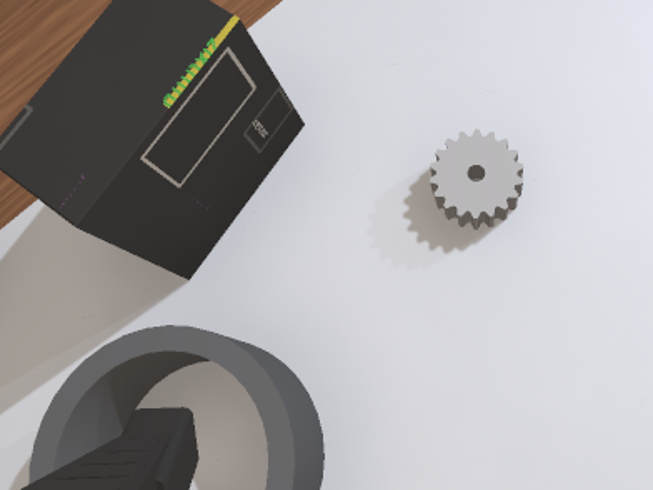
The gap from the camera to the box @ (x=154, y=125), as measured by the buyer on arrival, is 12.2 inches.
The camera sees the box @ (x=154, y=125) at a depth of 12.2 inches.
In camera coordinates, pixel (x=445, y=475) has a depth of 14.7 inches.
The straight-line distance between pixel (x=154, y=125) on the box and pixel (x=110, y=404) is 6 inches.
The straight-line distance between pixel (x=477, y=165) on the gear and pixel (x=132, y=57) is 7 inches.
